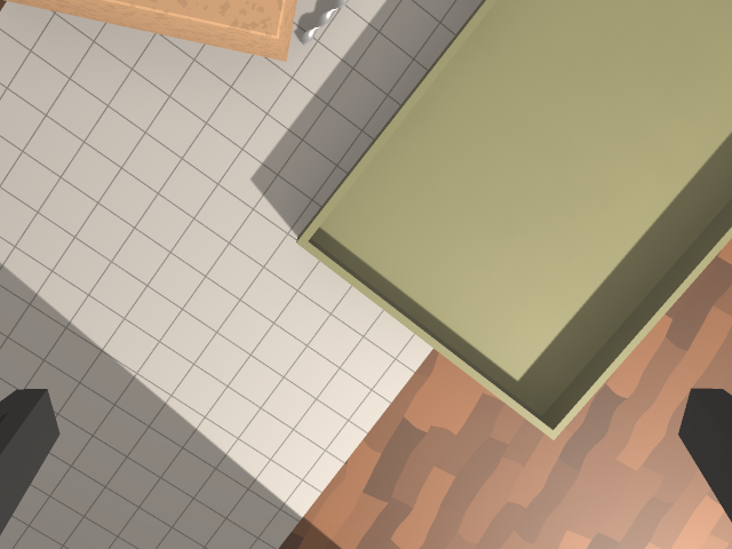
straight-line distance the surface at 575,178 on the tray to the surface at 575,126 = 2.5 centimeters
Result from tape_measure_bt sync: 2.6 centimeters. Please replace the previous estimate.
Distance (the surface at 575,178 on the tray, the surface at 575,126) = 2.6 centimeters
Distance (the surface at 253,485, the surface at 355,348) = 9.5 centimeters
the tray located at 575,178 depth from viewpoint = 33.6 centimeters
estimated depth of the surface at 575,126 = 33.1 centimeters
